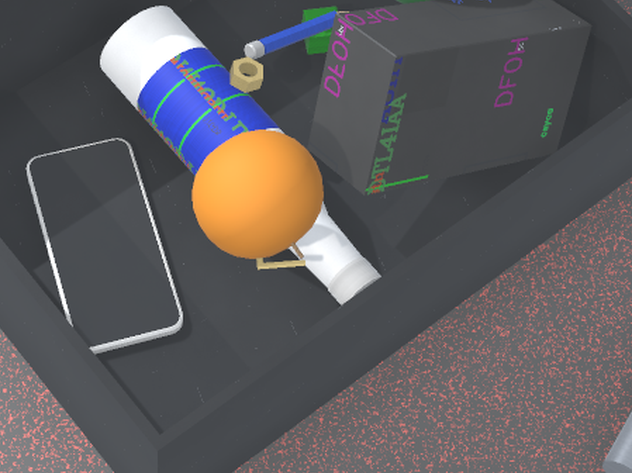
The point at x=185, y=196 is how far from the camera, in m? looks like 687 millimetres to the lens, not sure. 1.17 m
